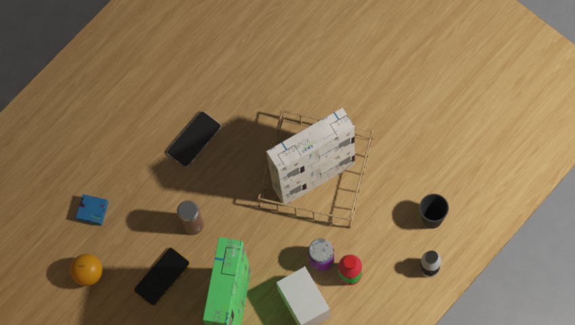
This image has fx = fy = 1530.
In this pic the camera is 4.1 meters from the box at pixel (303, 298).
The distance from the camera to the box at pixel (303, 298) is 4.1 meters.
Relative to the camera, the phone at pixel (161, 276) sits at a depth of 4.2 meters.
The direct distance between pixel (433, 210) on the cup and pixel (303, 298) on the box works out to 0.5 meters.
